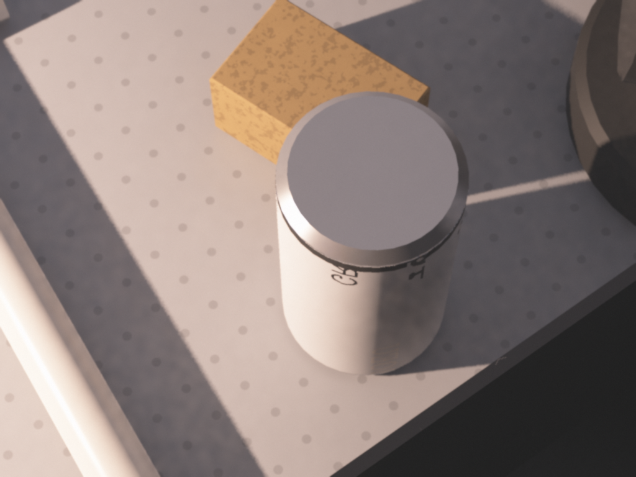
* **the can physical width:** 6 cm
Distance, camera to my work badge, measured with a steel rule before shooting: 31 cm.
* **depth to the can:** 52 cm
